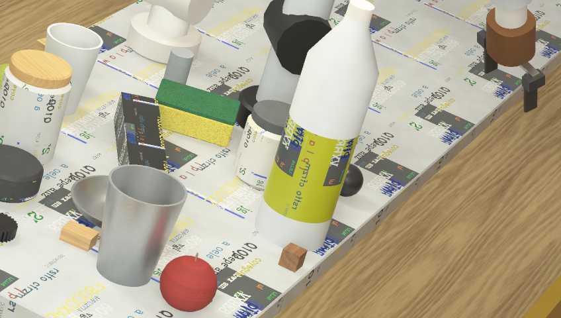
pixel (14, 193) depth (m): 2.65
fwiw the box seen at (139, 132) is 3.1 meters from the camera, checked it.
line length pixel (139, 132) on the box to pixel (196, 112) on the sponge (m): 0.14
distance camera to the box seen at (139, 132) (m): 3.1
